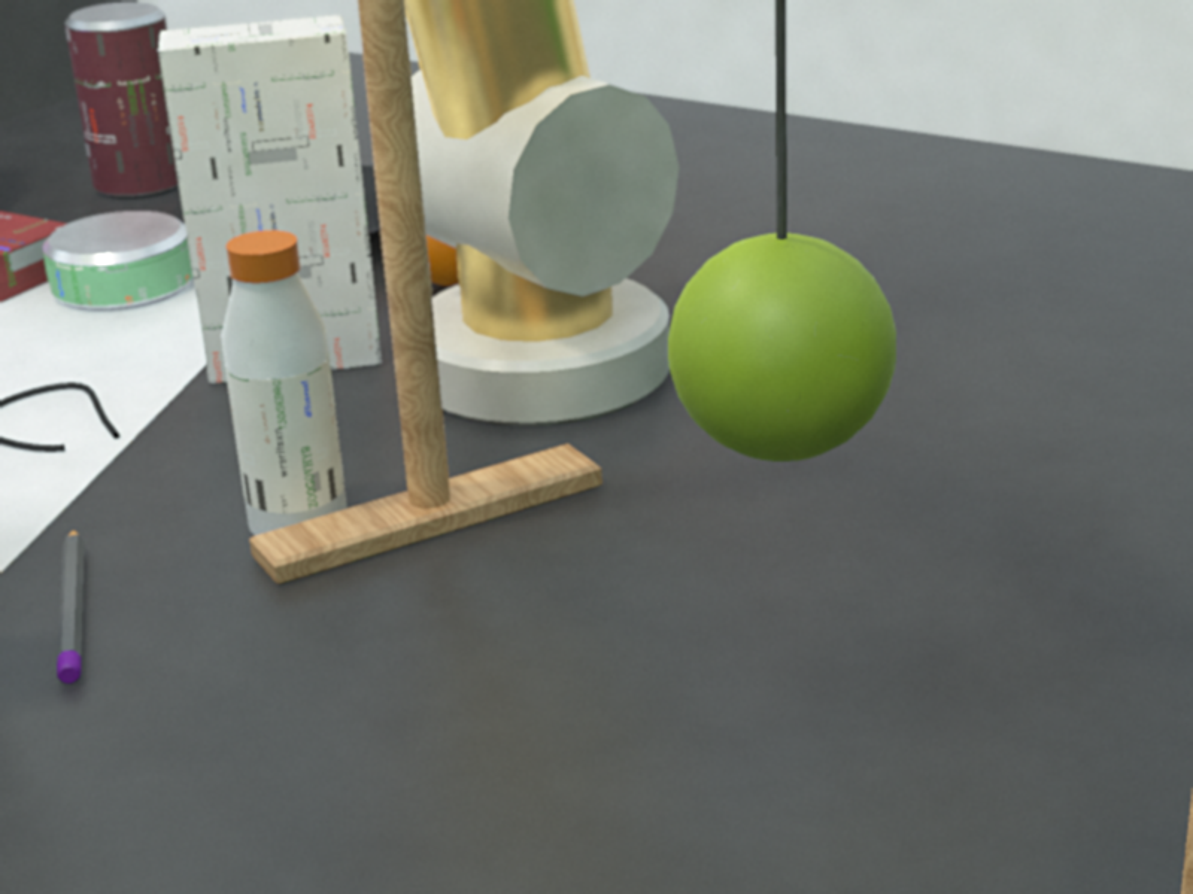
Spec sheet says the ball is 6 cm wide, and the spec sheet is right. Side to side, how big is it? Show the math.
Real span ~ 6.0 cm (your figure)
So the width is 6.0 cm.
